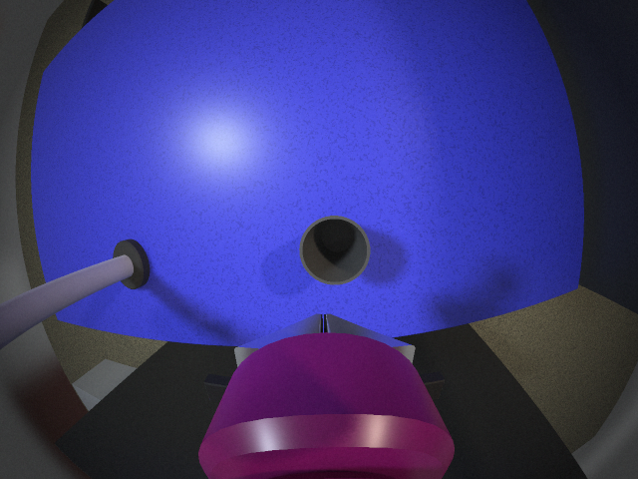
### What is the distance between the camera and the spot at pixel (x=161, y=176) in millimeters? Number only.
331

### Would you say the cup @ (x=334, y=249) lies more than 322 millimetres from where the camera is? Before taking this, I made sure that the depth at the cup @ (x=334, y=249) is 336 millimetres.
Yes

